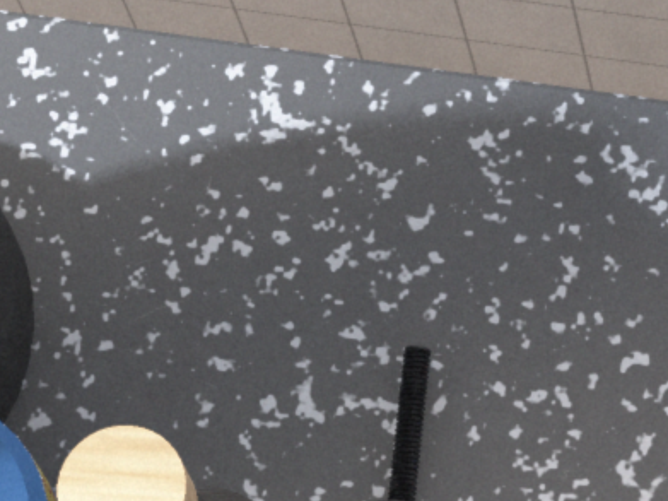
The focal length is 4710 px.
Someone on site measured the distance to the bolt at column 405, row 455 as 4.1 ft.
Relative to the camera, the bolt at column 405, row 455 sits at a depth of 4.1 ft.
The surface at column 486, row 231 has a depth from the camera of 4.2 ft.
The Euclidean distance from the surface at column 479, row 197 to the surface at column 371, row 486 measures 0.3 ft.
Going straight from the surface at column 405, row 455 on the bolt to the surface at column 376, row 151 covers 0.3 ft.
